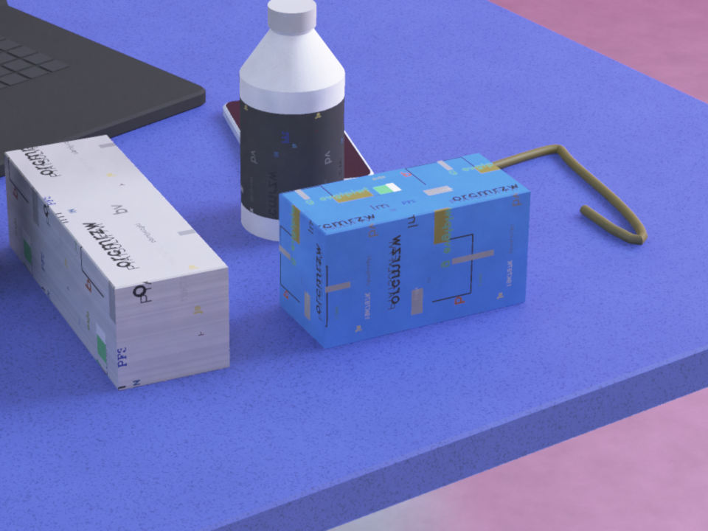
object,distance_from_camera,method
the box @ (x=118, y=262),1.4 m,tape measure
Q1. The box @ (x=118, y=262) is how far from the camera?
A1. 1.4 m

